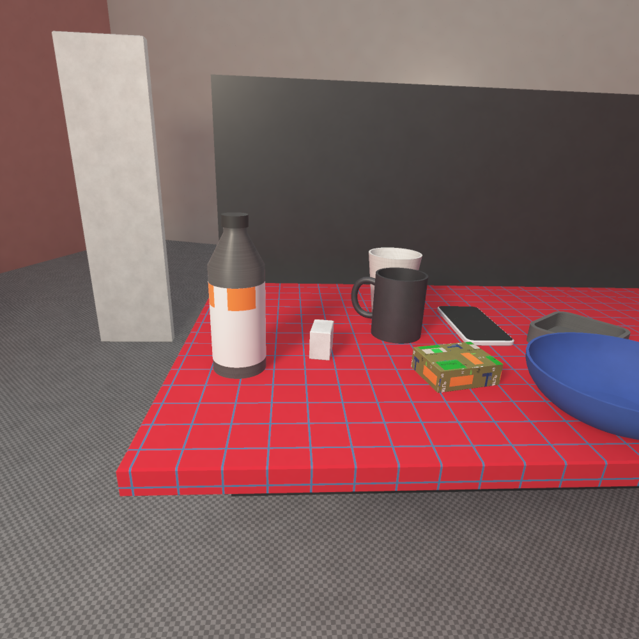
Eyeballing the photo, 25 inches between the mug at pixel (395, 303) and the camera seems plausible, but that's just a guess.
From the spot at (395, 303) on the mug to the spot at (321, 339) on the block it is 5 inches.
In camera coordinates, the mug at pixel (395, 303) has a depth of 24 inches.
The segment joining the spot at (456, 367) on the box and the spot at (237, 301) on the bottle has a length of 10 inches.
